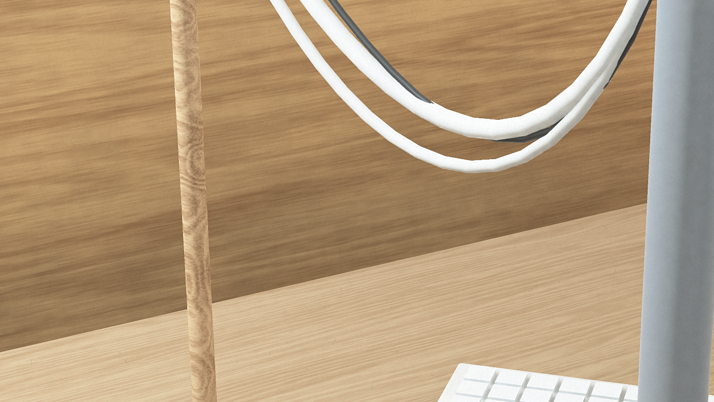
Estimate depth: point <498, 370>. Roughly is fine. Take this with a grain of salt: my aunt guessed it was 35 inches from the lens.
41 inches
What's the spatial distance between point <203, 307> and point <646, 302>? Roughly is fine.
12 inches
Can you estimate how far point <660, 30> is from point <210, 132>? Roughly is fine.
25 inches
